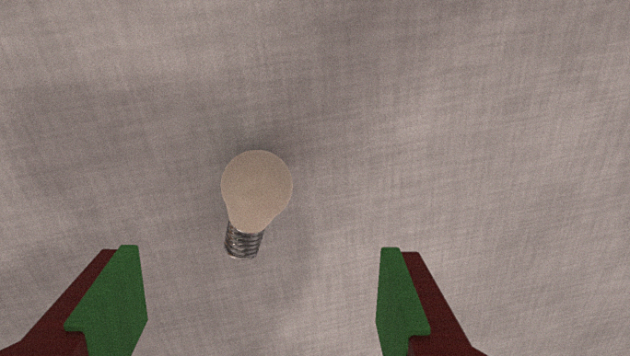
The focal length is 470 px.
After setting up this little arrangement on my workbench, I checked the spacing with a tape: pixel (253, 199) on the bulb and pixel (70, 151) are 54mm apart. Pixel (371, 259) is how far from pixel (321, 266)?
19mm
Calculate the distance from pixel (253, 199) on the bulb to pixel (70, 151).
54mm
